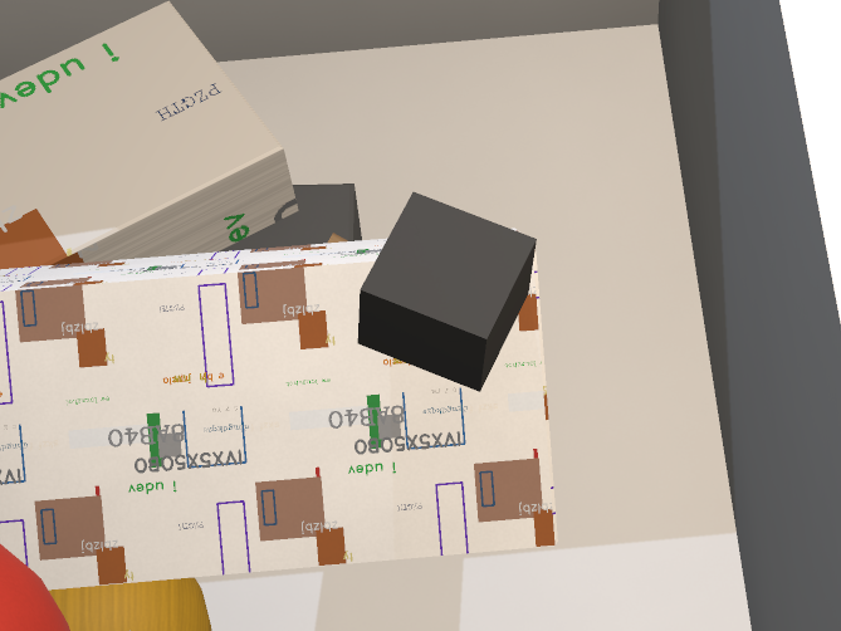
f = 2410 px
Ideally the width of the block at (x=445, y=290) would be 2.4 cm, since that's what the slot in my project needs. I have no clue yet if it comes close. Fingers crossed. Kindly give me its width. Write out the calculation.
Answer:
Depth ≈ 53.9 cm
Edge pixels: (374, 262), (516, 318)
Span in pixels = √((516 − 374)² + (318 − 262)²) = 153 px
Actual span = depth × span in pixels / focal length = 53.9 × 153 / 2410 = 3.4 cm
